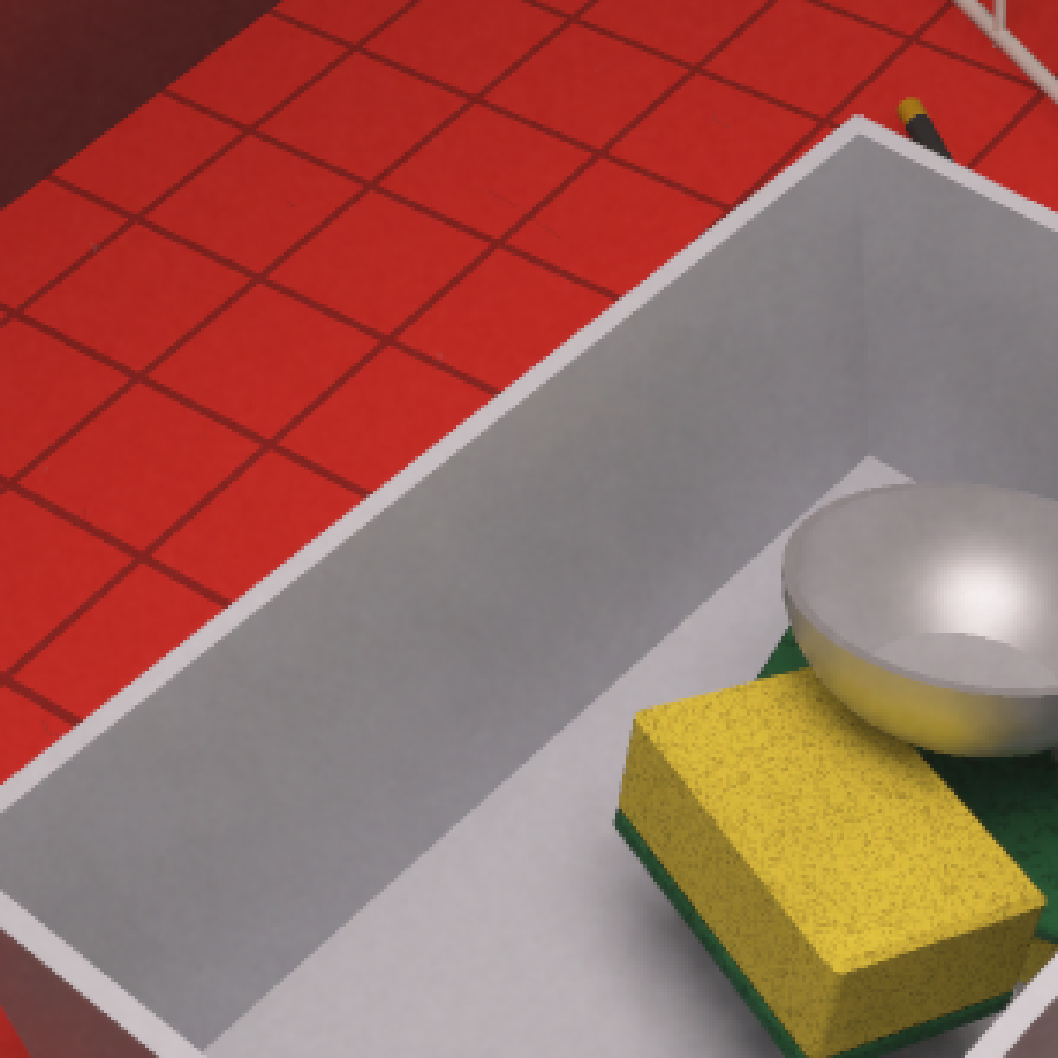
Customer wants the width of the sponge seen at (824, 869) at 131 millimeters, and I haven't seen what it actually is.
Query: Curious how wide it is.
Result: around 65 millimeters
